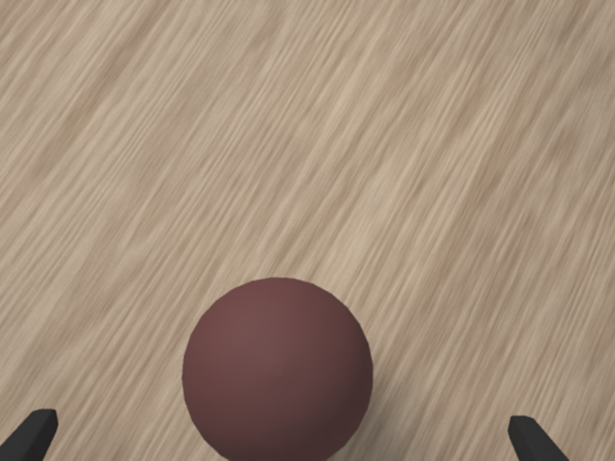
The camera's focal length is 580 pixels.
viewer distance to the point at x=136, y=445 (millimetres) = 192
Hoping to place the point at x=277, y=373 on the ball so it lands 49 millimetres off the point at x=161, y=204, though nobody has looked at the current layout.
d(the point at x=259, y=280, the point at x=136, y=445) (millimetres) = 74
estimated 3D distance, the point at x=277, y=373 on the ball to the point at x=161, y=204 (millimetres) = 94
